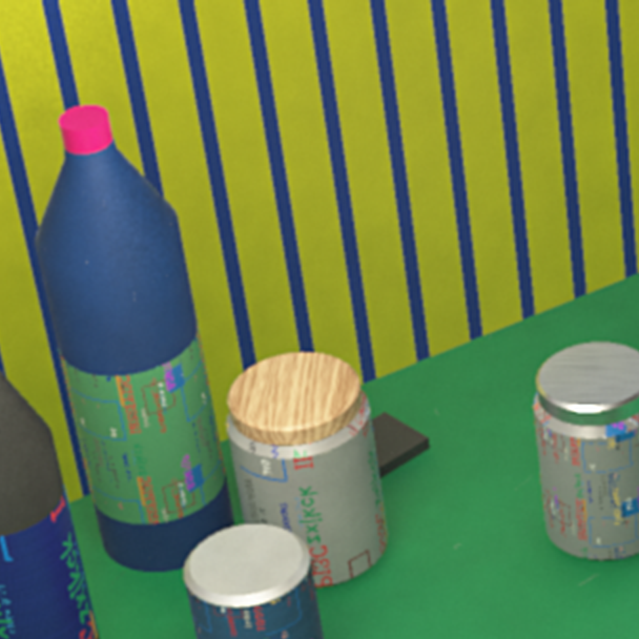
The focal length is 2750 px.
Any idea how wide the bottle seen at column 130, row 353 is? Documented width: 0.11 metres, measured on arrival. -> 0.11 metres
